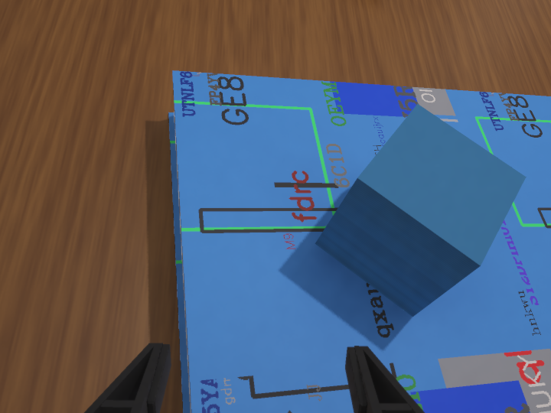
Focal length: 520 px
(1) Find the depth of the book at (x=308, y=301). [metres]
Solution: 0.153
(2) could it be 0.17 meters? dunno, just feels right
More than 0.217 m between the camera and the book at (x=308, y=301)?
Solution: no
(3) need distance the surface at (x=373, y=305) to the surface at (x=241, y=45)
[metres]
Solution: 0.14
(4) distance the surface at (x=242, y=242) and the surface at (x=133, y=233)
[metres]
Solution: 0.043
